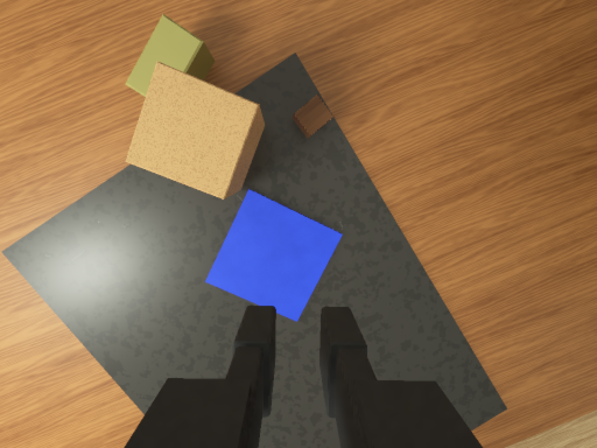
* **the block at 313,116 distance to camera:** 10.3 inches
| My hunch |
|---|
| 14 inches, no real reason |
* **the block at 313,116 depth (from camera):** 10.3 inches
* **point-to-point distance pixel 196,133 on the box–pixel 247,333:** 5.4 inches
